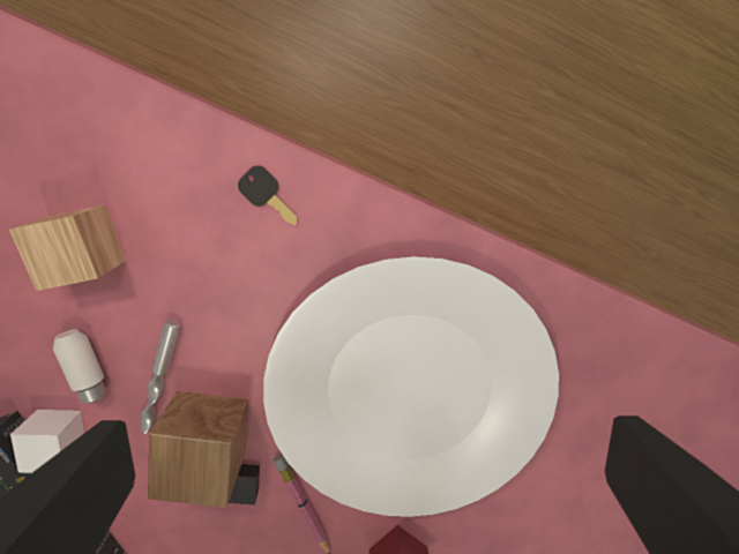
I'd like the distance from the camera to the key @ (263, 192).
323 mm
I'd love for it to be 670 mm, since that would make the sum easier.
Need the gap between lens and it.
323 mm
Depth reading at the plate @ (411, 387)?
368 mm
